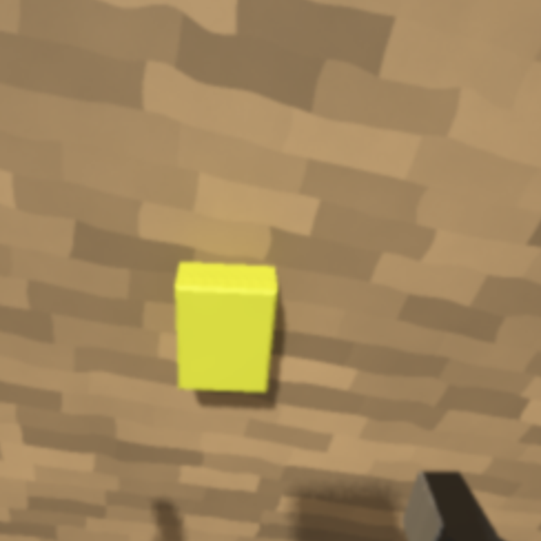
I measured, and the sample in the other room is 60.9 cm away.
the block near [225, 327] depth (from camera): 17.5 cm
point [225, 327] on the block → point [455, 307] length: 9.2 cm
